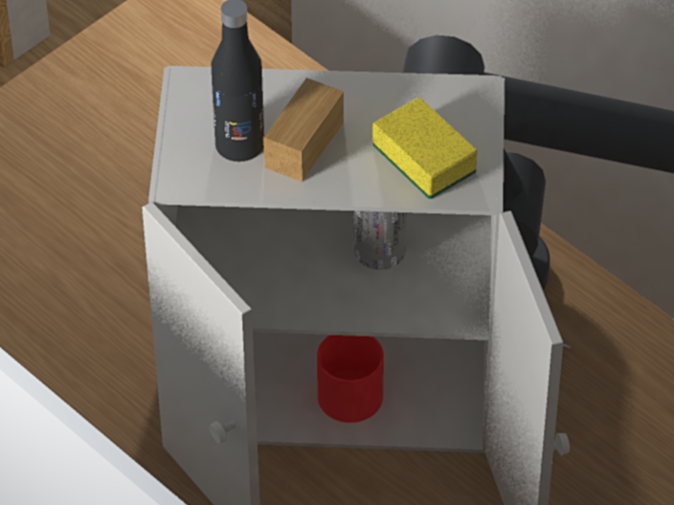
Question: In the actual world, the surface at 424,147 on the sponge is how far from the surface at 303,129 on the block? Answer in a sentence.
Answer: The straight-line distance between the surface at 424,147 on the sponge and the surface at 303,129 on the block is 0.14 metres.

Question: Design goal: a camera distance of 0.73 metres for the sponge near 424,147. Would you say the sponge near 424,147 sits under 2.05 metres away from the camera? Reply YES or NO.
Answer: NO

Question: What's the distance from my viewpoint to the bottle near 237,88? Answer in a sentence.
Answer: The depth of the bottle near 237,88 is 3.34 metres.

